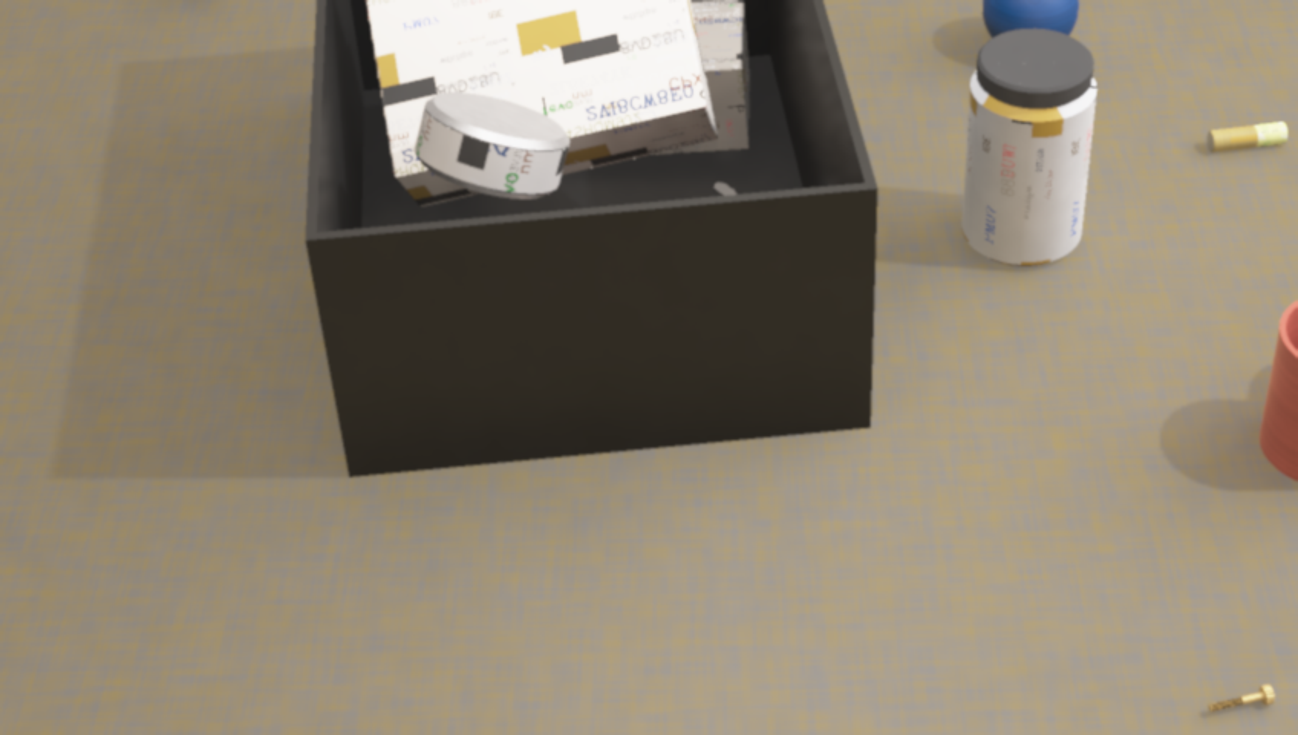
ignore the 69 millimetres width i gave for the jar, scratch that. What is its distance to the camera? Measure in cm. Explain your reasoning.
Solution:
Physical size ≈ 7.2 cm
Edge pixels: (968, 143), (1088, 151)
Size in the image = √((1088 - 968)² + (151 - 143)²) = 120 px
Focal length ≈ 2190 px
Distance from the camera = focal length · physical size / size in the image = 2190 · 7.2 / 120 = 131.4 cm
